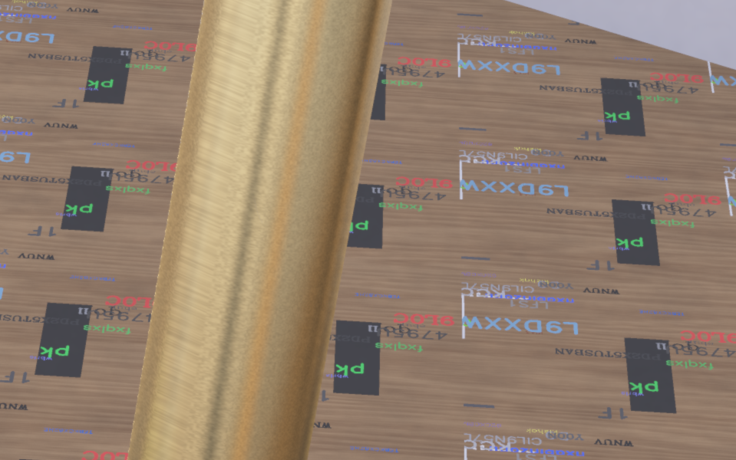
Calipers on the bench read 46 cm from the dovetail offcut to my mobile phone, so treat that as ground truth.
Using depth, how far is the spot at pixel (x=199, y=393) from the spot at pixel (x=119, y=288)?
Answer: The segment joining the spot at pixel (x=199, y=393) and the spot at pixel (x=119, y=288) has a length of 220.2 cm.
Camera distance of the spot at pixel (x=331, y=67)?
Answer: The range from the camera to the spot at pixel (x=331, y=67) is 89.4 cm.
